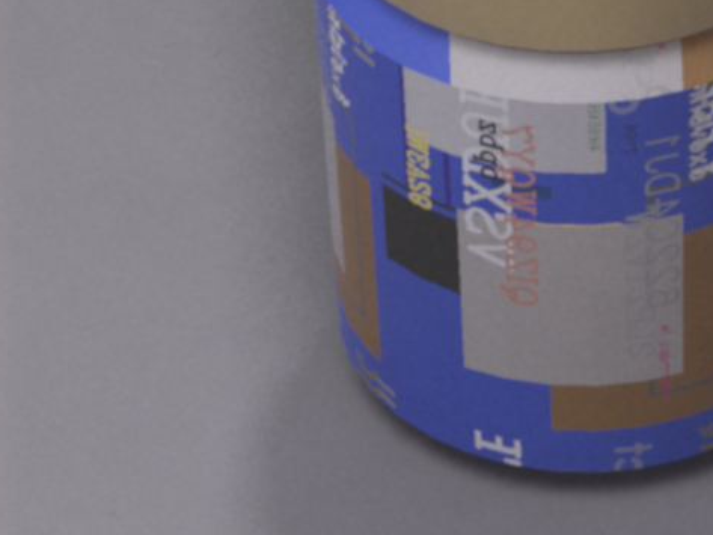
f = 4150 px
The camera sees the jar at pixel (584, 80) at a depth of 600 millimeters.
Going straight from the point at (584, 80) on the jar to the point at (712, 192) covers 30 millimeters.
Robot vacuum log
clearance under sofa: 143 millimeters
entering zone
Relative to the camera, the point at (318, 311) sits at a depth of 689 millimeters.
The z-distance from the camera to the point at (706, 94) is 603 millimeters.
